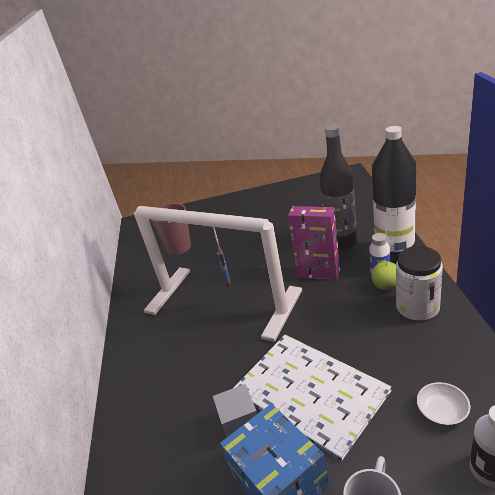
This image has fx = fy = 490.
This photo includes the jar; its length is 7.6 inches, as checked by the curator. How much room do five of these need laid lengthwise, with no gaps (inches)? It works out to 38 inches.
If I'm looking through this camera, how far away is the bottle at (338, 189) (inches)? Depth: 58 inches.
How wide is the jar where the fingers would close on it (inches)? 4.2 inches
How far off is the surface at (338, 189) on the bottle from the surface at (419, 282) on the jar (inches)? Straight line: 15.6 inches.
